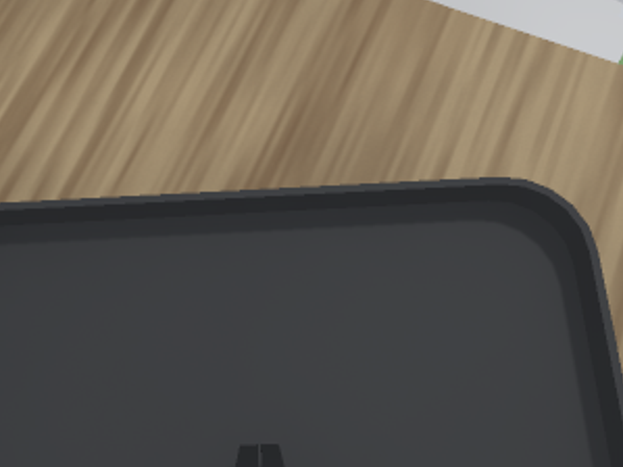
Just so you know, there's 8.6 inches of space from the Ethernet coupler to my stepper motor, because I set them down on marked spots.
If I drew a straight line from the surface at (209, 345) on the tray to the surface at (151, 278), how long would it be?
1 inch

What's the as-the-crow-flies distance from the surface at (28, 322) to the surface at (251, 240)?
2.6 inches

